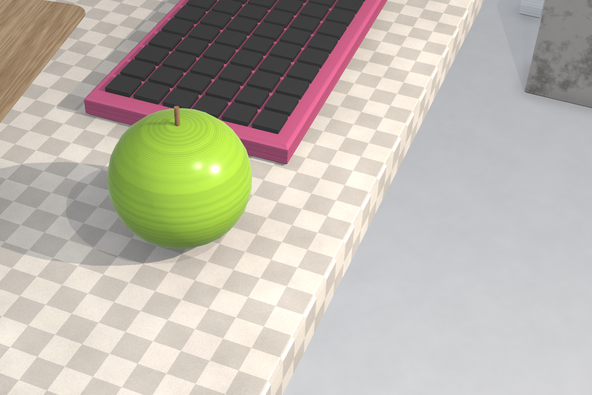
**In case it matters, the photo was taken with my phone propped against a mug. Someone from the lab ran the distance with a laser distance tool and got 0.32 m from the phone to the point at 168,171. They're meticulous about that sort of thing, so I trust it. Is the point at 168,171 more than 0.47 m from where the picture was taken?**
no

